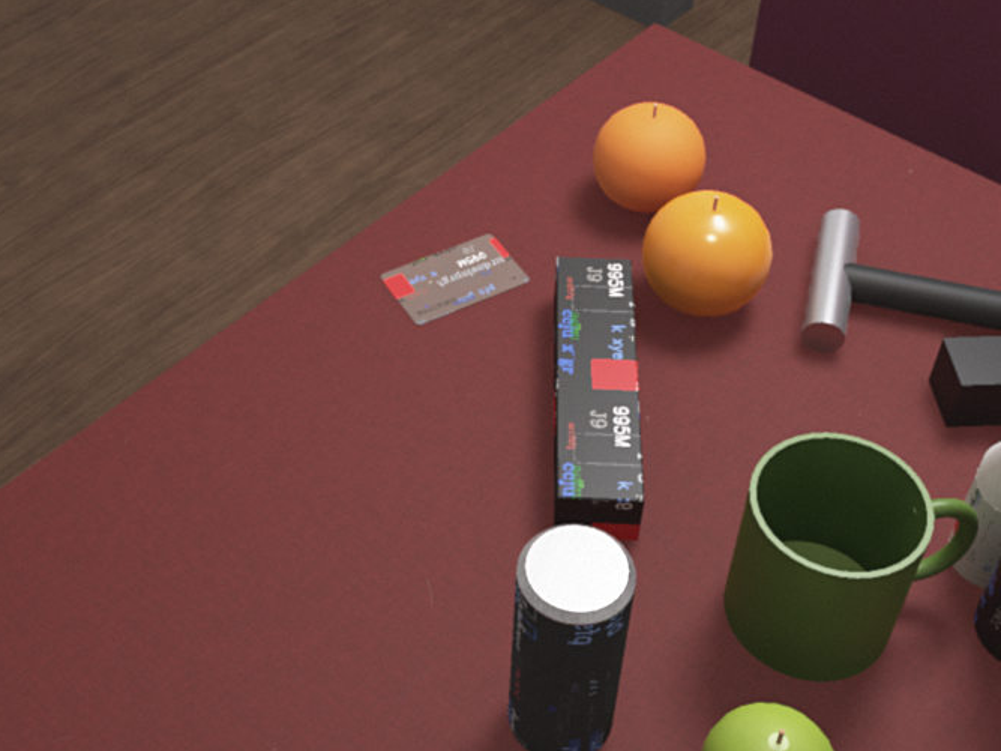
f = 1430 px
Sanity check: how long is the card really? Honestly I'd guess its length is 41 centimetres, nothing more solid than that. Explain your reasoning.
Depth ≈ 95.6 cm
Edge pixels: (398, 300), (509, 257)
Apparent size = sqrt((509 - 398)^2 + (300 - 257)^2) = 119 px
True size = depth * apparent size / focal length = 95.6 * 119 / 1430 = 8.0 cm
